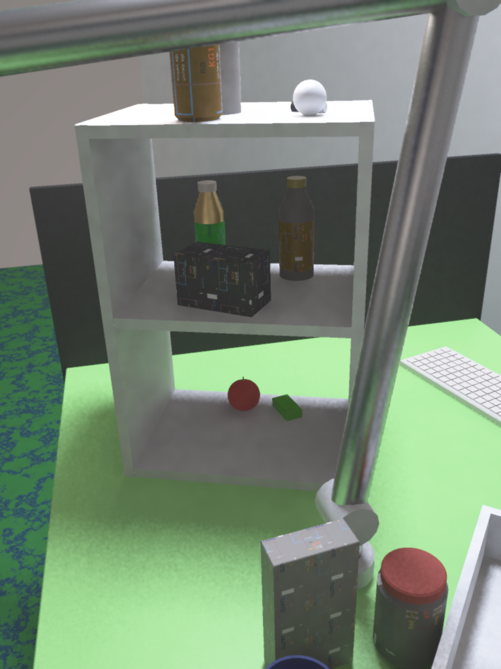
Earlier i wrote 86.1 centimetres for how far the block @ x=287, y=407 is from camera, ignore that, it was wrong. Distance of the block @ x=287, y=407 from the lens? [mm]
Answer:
1147
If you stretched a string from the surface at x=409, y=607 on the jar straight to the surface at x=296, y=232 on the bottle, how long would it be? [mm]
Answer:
565
